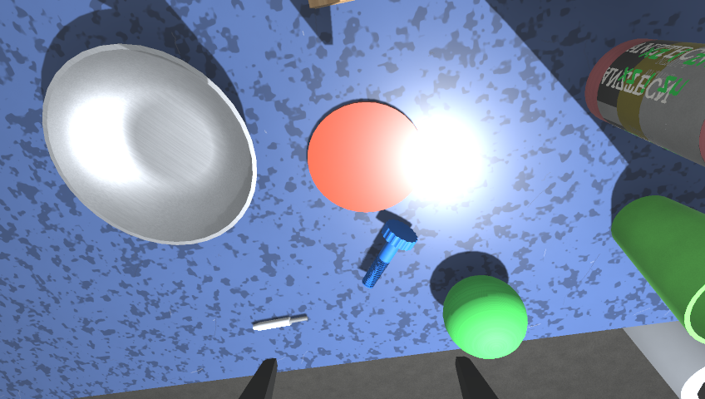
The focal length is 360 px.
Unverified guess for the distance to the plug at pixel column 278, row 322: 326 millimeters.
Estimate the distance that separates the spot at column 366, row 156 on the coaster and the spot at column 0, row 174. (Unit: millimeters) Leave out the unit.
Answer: 302
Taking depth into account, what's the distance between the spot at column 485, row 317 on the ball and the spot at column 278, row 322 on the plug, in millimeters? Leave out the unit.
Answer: 194
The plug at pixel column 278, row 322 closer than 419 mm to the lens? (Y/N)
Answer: Y.
